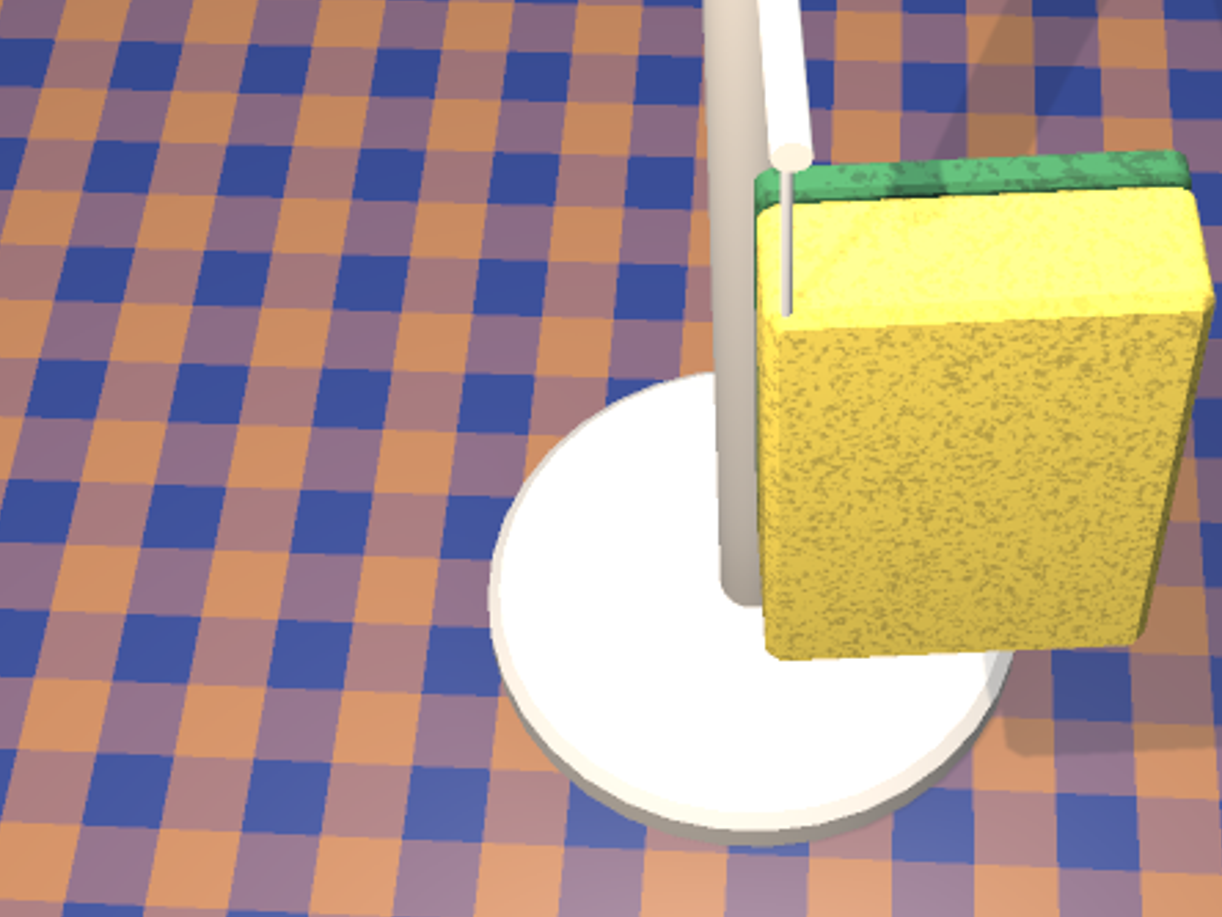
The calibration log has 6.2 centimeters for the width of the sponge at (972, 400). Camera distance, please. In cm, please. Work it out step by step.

Physical size = 6.2 cm (given)
Opposite edges: (758, 415), (1195, 395)
Size in pixels = sqrt((1195 - 758)^2 + (415 - 395)^2) = 437 px
Focal length: about 2690 px
Depth = focal length * physical size / size in pixels = 2690 * 6.2 / 437 = 38.2 cm
